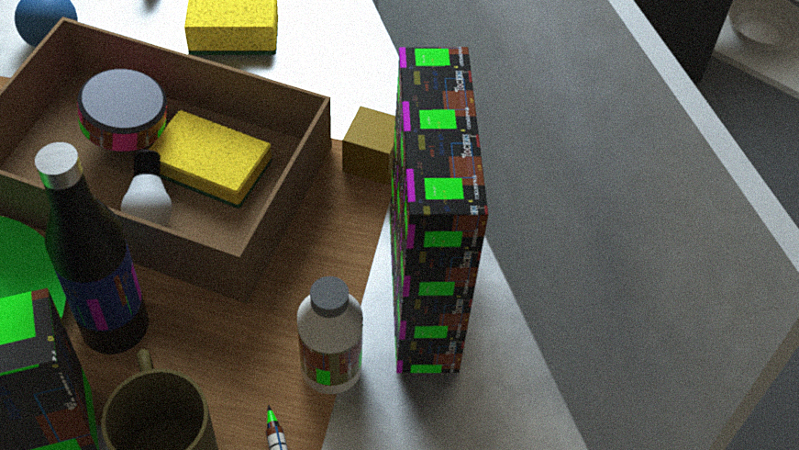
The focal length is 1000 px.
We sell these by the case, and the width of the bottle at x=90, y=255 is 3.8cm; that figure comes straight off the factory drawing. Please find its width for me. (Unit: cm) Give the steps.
Physical size = 3.8 cm (your figure)
So the width is 3.8 cm.
